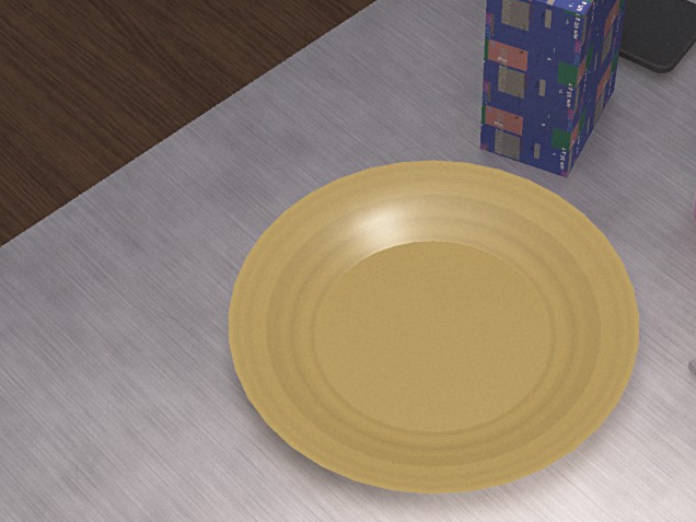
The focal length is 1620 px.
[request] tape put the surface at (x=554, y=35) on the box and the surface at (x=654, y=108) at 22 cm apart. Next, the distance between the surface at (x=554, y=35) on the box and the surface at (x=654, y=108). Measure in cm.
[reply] The answer is 22 cm.
